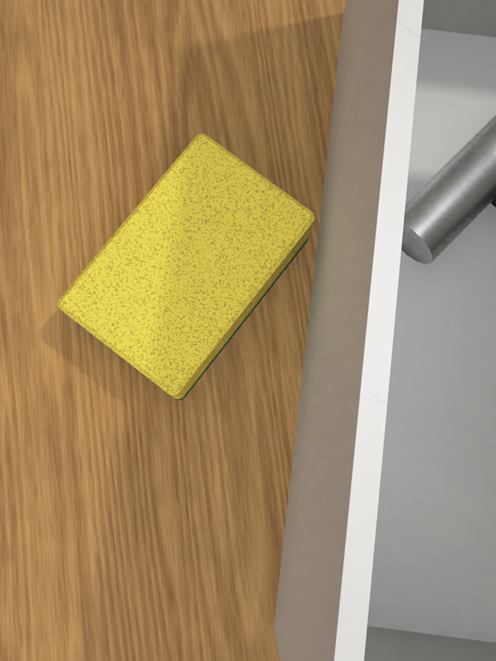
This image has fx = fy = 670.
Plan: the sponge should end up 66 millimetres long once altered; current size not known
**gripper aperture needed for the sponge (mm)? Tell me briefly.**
68 millimetres wide.

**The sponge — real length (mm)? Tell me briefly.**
around 100 millimetres

